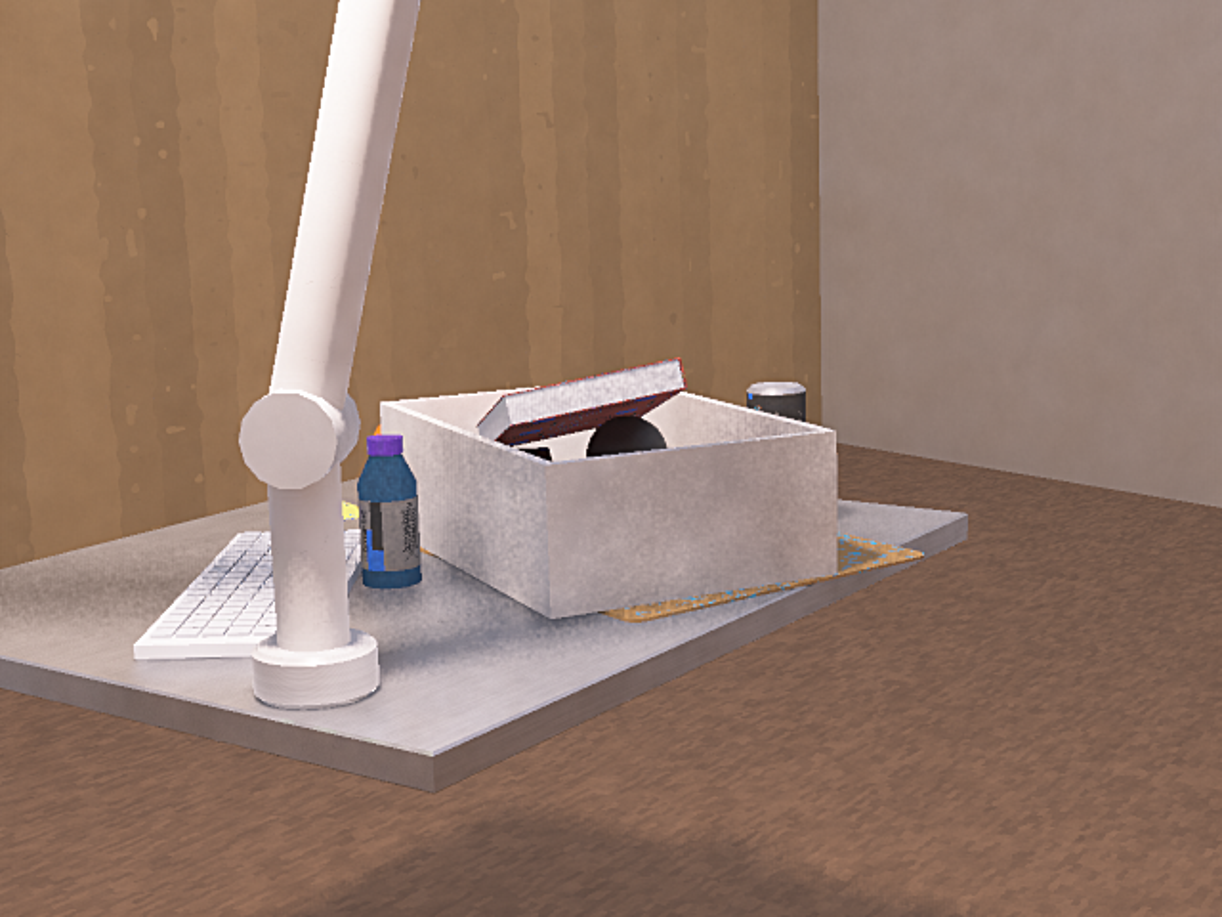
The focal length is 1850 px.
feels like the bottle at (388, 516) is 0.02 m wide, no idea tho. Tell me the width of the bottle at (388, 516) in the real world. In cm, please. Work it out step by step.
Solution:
Depth ≈ 153.4 cm
Opposite edges: (360, 512), (417, 509)
Apparent span = √((417 - 360)² + (512 - 509)²) = 57 px
True span = depth × apparent span / focal length = 153.4 × 57 / 1850 = 4.7 cm
